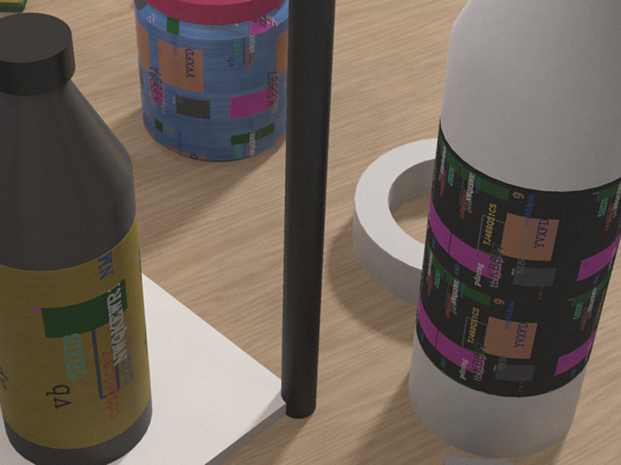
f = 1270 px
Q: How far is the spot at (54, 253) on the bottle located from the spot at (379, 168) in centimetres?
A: 24.8 cm
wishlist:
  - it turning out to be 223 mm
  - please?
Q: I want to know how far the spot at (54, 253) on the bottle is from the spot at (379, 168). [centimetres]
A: 24.8 cm
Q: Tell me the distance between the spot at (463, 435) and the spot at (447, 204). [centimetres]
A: 11.7 cm
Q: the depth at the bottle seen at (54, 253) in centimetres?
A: 44.3 cm
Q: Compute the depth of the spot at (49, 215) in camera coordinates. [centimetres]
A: 43.4 cm
